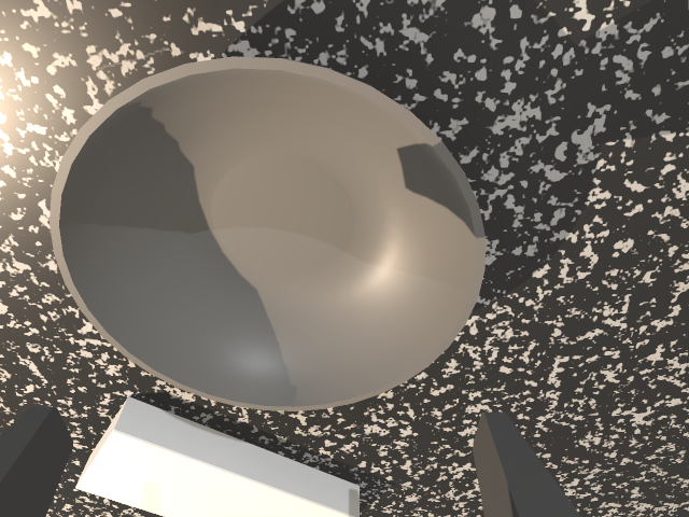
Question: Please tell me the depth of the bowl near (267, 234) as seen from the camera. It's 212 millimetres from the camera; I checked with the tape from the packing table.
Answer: 212 millimetres.

